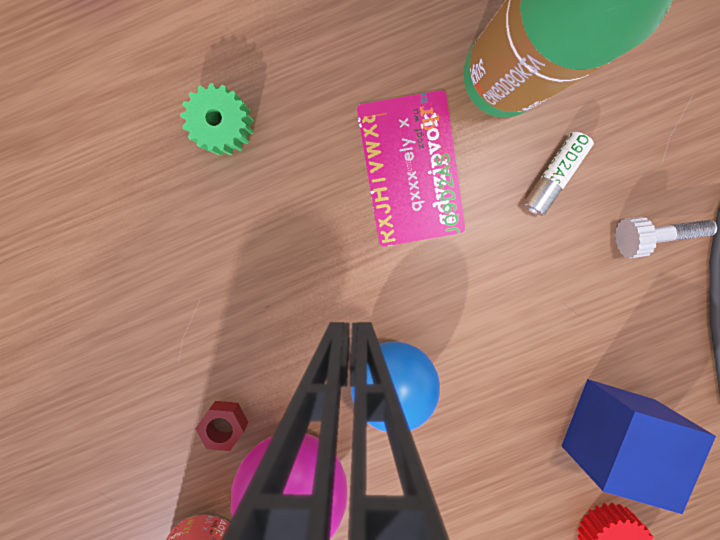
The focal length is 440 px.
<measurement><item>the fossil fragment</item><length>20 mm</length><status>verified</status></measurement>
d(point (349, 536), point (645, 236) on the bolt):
256 mm.
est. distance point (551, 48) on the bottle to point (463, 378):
194 mm.
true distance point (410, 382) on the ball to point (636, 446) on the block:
130 mm.
